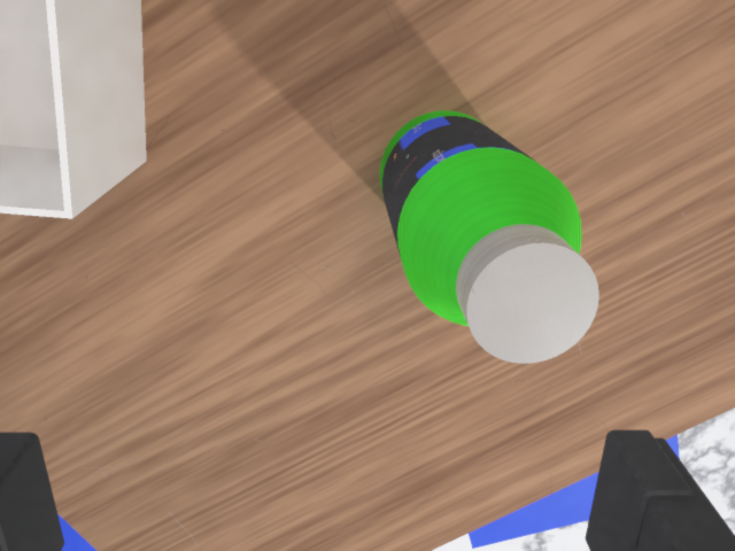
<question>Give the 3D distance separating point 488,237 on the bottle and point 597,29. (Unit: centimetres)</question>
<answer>13.8</answer>
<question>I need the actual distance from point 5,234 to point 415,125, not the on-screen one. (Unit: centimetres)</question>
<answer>17.4</answer>
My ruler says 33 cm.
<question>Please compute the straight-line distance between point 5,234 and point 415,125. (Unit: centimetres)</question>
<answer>33</answer>
